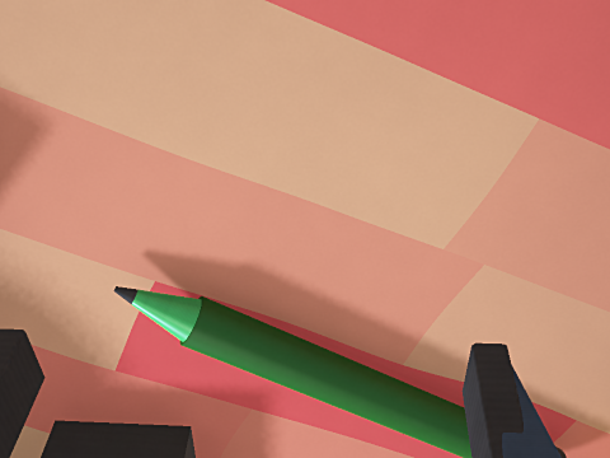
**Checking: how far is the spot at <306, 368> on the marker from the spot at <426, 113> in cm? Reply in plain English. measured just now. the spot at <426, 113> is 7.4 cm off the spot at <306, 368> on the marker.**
It comes to 7.4 cm.

